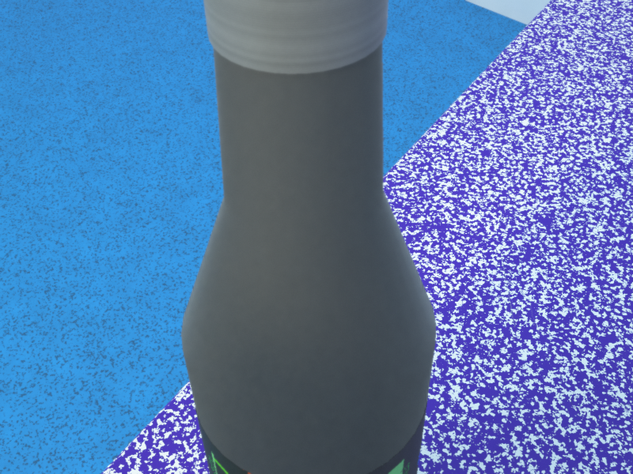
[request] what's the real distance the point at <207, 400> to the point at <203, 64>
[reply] The point at <207, 400> and the point at <203, 64> are 2278 millimetres apart.
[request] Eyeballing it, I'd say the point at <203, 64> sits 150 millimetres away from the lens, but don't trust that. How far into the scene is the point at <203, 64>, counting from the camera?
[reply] The camera sees the point at <203, 64> at a depth of 2348 millimetres.
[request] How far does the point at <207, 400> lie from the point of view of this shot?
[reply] Relative to the camera, the point at <207, 400> sits at a depth of 167 millimetres.
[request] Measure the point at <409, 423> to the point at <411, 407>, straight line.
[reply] A straight line from the point at <409, 423> to the point at <411, 407> would be 6 millimetres long.
